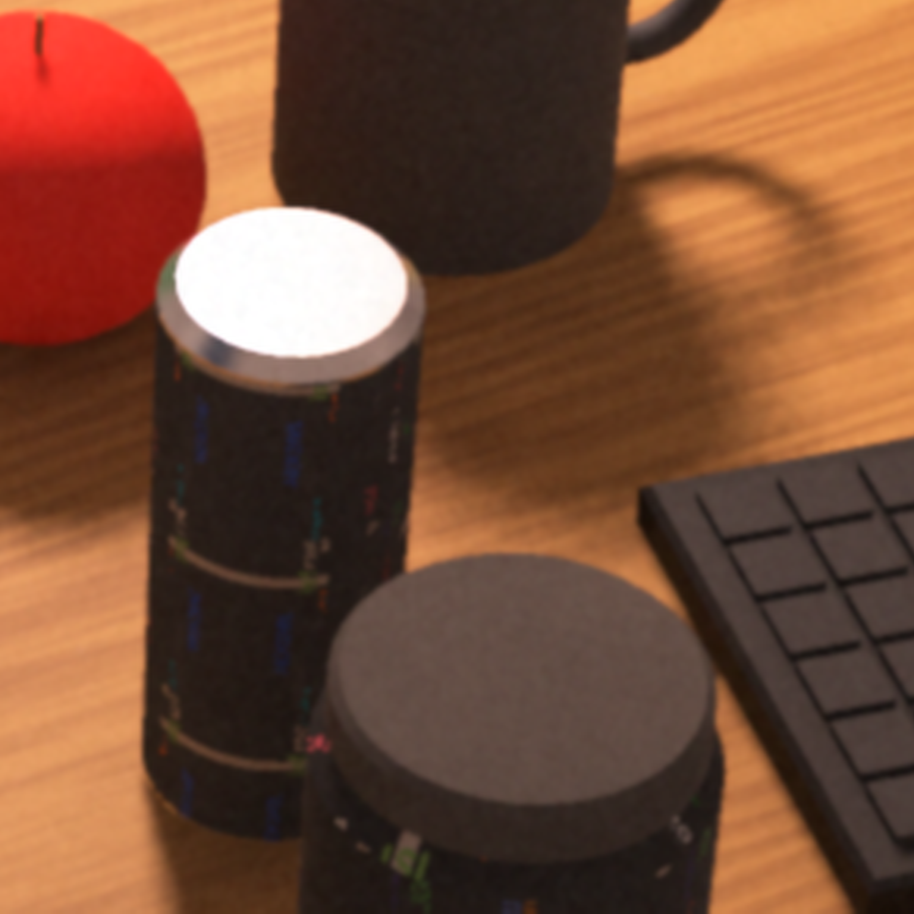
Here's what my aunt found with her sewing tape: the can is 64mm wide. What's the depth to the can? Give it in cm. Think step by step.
True size = 6.4 cm, as given
Edges: (148, 523), (406, 531)
Size in the image = √((406 − 148)² + (531 − 523)²) = 258 px
Focal length ≈ 5770 px
Distance = focal length × true size / size in the image = 5770 × 6.4 / 258 = 143.1 cm
